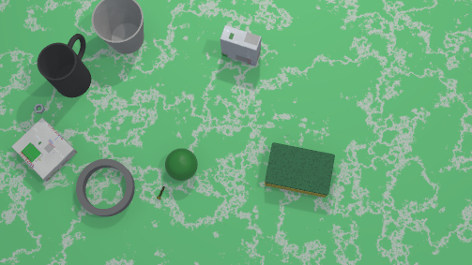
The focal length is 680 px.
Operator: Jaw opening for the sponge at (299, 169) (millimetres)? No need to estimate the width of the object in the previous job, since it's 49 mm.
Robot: 74 mm
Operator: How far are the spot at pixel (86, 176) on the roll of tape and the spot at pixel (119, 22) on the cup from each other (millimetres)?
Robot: 294 mm
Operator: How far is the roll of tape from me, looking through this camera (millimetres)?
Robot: 1181 mm
